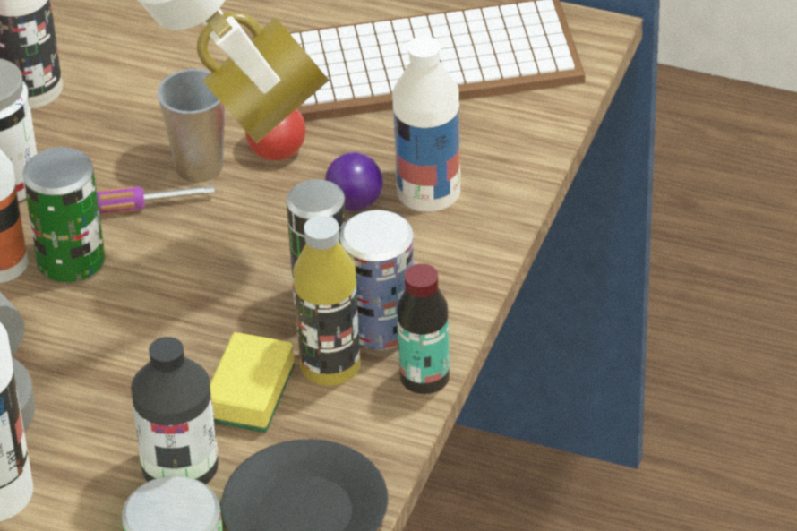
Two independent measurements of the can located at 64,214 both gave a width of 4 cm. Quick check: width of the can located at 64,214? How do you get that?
True span ~ 4.0 cm (your figure)
There's nothing to calculate: the width is 4.0 cm.
